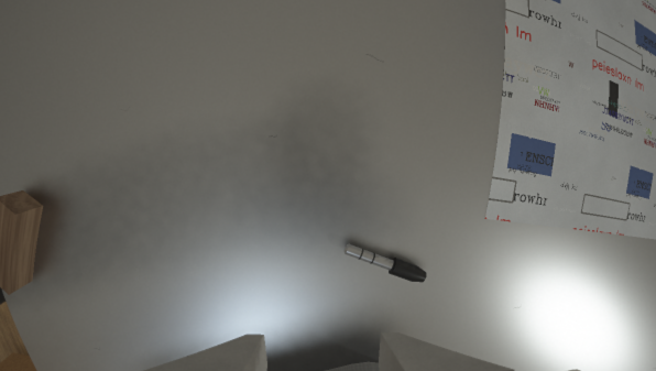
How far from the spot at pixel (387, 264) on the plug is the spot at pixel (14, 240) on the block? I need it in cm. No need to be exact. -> 25 cm
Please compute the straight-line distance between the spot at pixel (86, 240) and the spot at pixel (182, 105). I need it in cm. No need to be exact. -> 12 cm
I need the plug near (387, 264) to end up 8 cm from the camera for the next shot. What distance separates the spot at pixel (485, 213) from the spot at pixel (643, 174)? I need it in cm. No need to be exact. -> 16 cm
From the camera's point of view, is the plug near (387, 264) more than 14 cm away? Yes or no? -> yes
